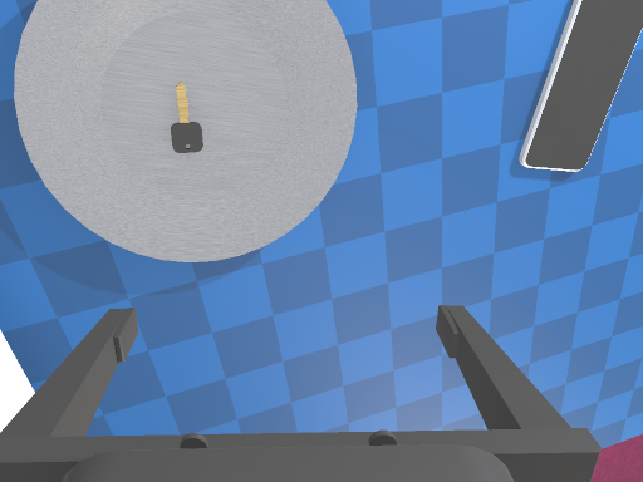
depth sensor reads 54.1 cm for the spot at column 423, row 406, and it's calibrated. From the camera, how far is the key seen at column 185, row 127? 33 cm
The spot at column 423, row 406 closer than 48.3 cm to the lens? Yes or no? no
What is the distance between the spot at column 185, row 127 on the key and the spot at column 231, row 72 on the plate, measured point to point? 4.7 cm
